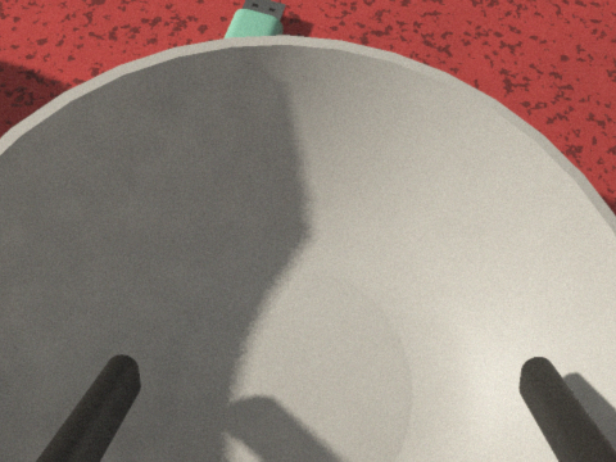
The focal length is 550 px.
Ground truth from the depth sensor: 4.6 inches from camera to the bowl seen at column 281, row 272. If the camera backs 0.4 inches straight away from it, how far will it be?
5 inches.

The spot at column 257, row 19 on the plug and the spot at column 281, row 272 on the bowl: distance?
2.6 inches.

